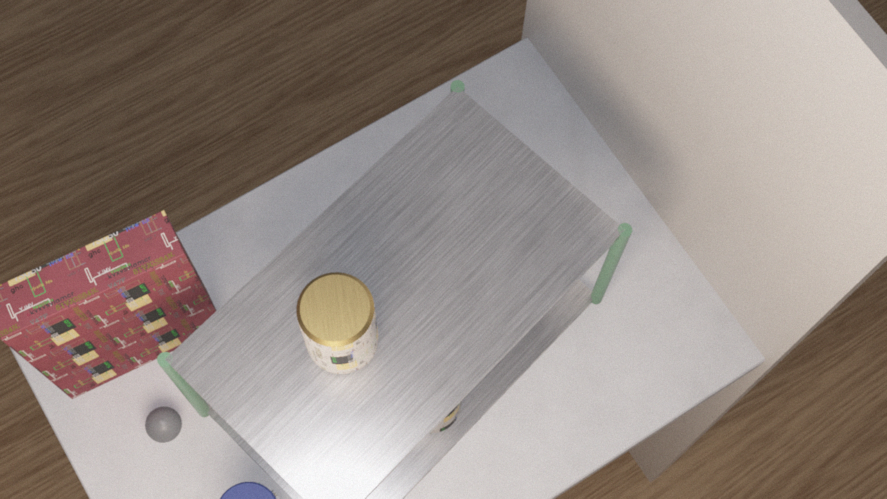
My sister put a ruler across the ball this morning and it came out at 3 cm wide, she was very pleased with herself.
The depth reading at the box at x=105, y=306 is 92 cm.
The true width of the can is 5 cm.
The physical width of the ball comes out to 3 cm.
